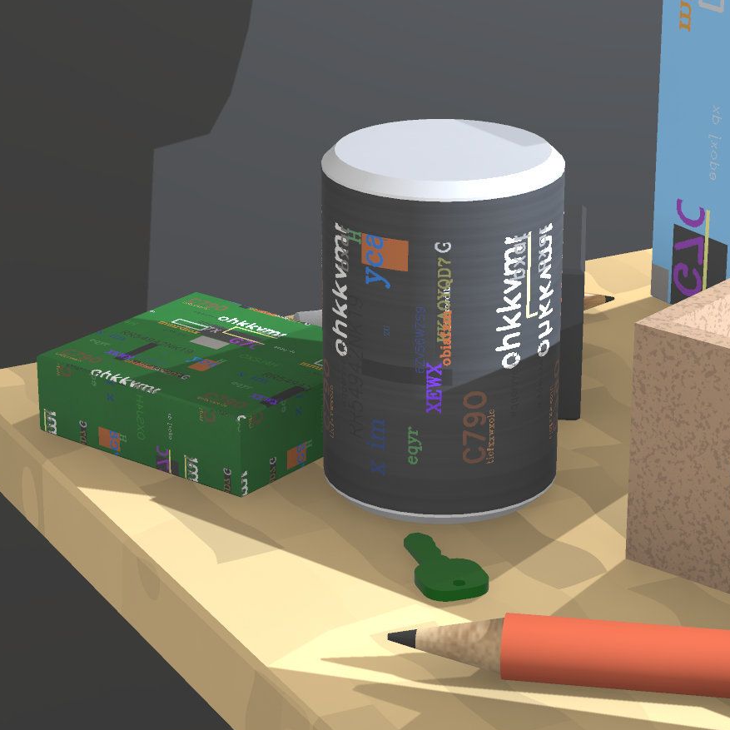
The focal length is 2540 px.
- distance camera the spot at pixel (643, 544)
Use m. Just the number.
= 0.751
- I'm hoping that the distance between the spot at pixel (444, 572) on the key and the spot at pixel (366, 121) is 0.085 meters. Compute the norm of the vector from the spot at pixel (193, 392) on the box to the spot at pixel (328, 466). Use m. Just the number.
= 0.05
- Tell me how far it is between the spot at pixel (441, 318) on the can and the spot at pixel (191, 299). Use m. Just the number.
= 0.161
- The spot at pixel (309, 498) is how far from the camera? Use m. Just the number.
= 0.798
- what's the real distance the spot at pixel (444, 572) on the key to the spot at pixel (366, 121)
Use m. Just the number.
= 0.545
